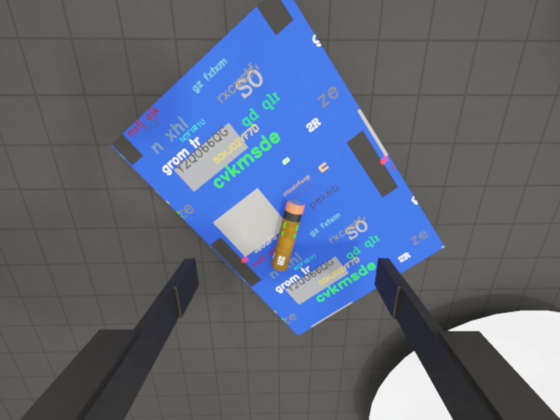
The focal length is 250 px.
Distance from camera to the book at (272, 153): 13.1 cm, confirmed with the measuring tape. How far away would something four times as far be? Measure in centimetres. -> 52.4 cm
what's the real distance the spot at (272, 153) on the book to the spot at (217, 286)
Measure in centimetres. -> 9.7 cm
